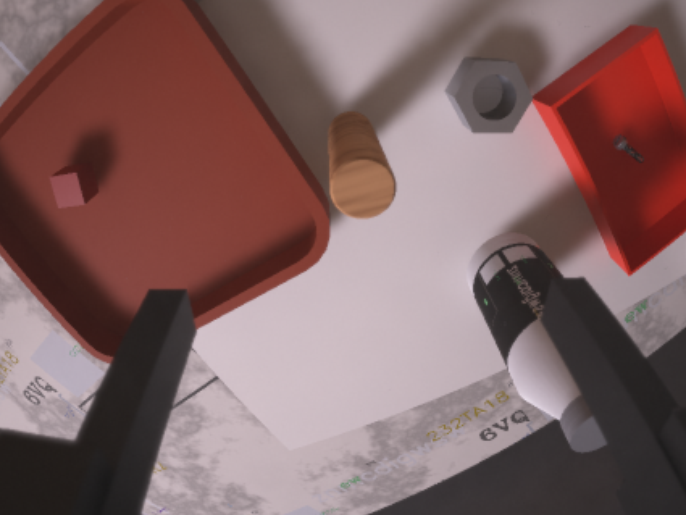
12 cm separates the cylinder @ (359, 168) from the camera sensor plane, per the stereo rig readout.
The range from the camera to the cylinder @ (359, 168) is 12 cm.
